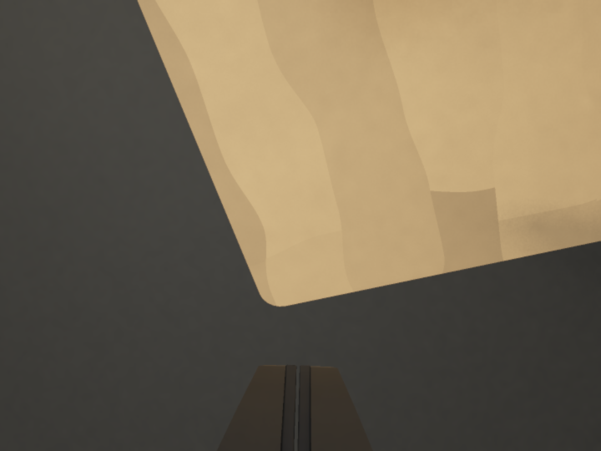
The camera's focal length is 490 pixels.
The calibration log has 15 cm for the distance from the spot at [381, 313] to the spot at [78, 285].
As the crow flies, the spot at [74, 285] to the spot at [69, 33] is 12 cm.
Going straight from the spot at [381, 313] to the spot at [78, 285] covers 15 cm.
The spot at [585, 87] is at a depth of 18.5 cm.
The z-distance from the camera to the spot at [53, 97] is 19.4 cm.
